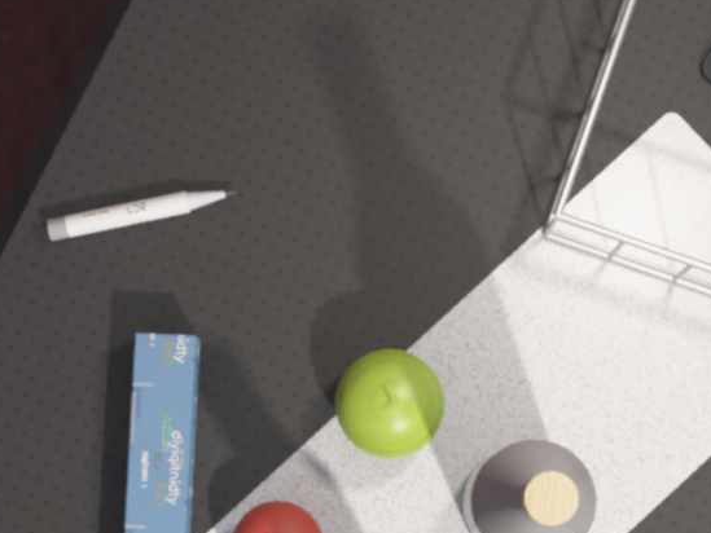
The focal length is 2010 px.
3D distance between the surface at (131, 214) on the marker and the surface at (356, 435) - 23 cm
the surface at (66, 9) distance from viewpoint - 203 cm
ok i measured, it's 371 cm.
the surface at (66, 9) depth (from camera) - 371 cm
